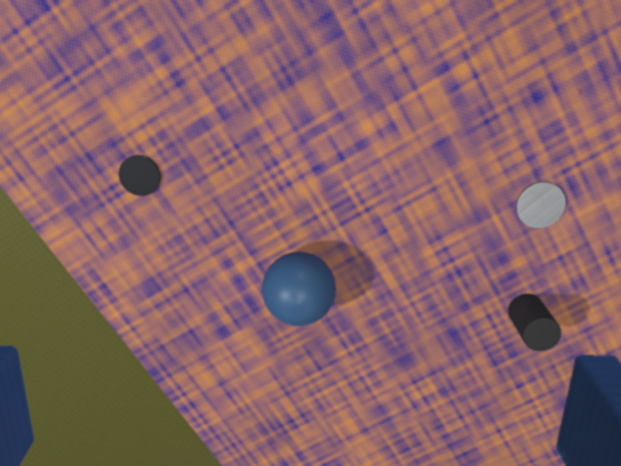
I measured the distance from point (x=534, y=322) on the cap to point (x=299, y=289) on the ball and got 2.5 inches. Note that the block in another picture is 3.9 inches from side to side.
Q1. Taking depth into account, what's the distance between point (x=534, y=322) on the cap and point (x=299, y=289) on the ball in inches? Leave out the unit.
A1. 2.5

